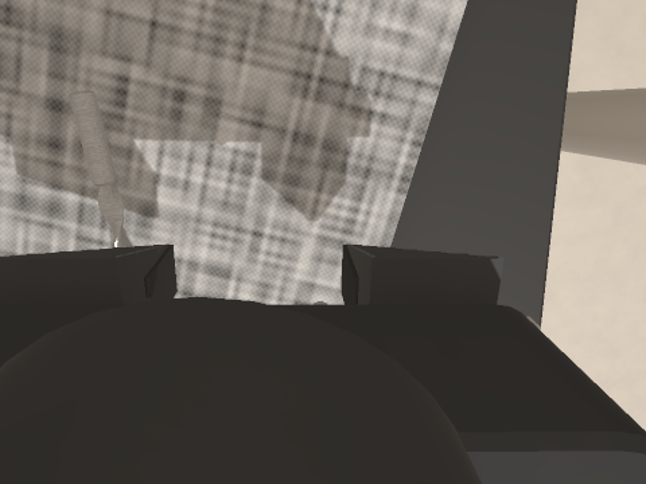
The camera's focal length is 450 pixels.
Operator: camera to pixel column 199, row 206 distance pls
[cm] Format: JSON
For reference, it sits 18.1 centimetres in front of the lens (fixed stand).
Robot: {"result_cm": 18.1}
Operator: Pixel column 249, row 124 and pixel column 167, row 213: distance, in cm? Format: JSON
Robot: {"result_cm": 4.9}
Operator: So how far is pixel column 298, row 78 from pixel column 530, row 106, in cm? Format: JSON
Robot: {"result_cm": 9}
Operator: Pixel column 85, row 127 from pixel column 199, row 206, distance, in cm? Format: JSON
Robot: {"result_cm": 5.1}
